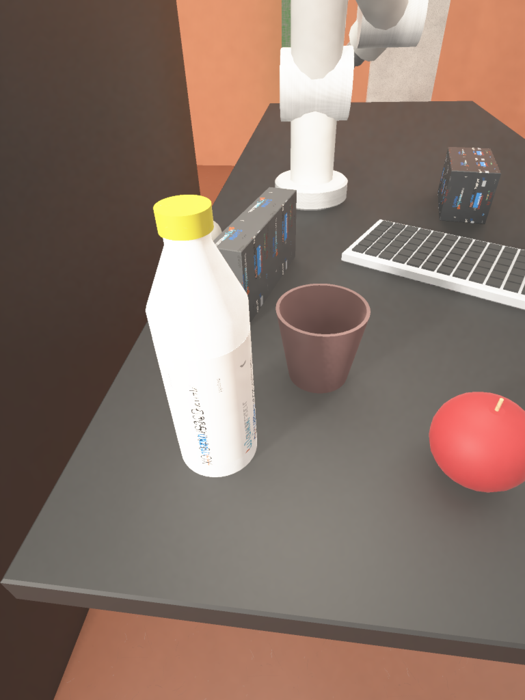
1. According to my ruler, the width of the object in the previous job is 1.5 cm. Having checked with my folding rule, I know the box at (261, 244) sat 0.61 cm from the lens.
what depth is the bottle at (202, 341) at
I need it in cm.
23.8 cm
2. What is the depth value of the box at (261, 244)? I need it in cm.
It looks closer to 45.5 cm, so I'd double-check that 0.61 cm.
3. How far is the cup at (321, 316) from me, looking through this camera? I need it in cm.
40.5 cm
